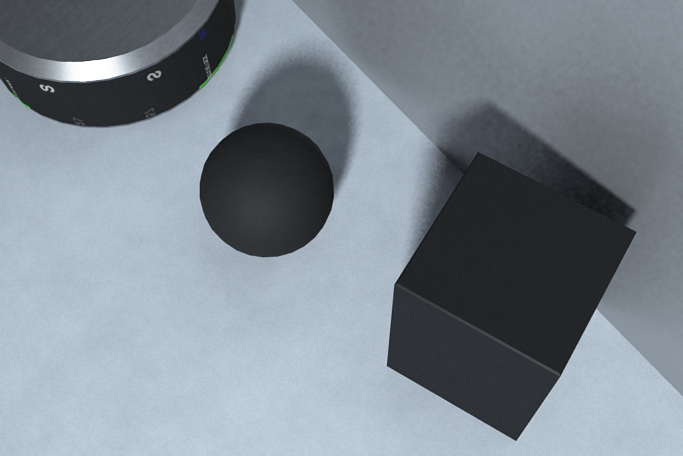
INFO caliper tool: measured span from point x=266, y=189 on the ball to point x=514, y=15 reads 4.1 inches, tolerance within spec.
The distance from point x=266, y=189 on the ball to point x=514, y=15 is 4.1 inches.
